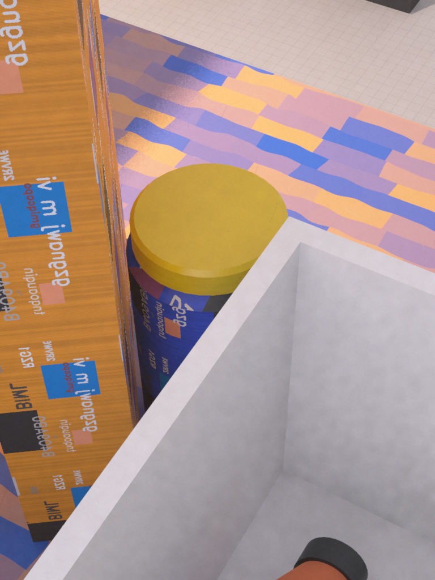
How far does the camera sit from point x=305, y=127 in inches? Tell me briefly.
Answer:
Point x=305, y=127 sits about 26.6 in away.
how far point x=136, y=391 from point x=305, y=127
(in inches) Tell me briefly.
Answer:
Around 9.4 in.
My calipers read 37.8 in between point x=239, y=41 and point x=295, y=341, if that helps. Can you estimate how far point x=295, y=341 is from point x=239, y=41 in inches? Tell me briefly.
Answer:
The answer is 37.8 in.
